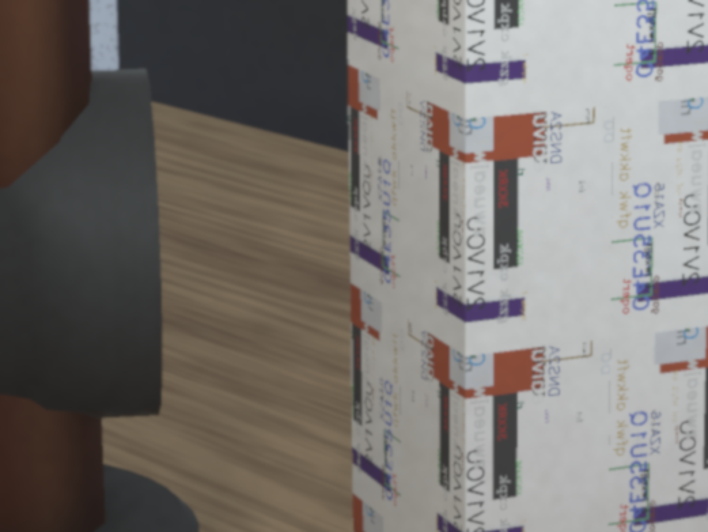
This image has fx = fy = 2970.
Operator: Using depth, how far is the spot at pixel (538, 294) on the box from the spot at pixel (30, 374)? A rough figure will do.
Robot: 14cm
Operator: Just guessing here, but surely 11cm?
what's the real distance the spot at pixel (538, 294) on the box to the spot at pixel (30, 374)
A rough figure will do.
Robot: 14cm
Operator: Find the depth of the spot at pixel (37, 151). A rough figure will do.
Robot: 72cm
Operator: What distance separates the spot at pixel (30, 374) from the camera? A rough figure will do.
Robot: 73cm
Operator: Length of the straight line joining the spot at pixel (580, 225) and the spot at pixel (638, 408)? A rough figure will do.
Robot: 5cm
